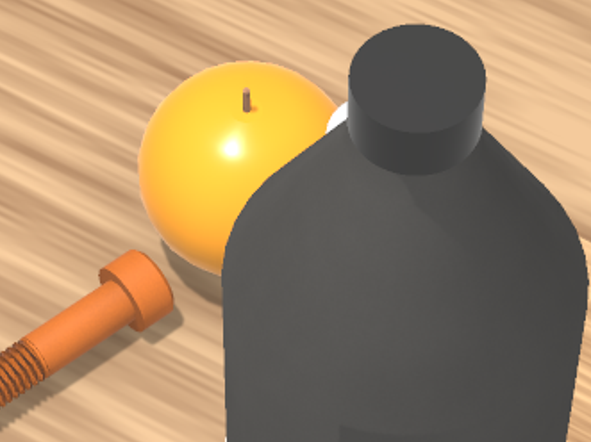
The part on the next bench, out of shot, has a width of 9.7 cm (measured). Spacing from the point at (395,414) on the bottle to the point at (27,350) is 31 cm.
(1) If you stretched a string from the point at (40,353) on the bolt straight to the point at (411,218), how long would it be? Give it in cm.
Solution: 34 cm
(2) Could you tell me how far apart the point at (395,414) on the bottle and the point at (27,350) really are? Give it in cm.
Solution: 31 cm
